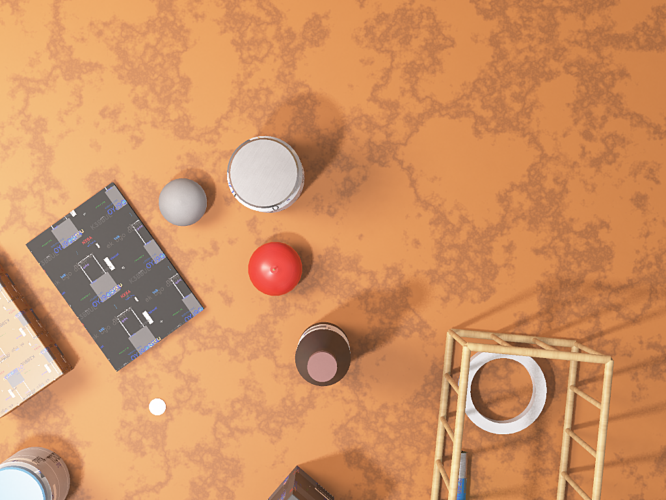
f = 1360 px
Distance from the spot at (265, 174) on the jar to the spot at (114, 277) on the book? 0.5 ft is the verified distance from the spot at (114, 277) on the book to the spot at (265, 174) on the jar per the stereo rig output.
0.5 ft

